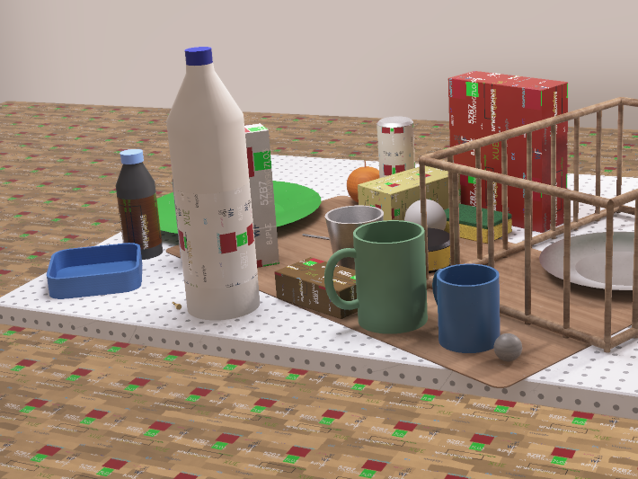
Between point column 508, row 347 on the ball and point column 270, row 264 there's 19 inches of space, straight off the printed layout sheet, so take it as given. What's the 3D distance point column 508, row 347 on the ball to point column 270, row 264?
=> No need to estimate: it's 19 inches.
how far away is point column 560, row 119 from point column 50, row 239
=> Straight line: 155.2 inches.
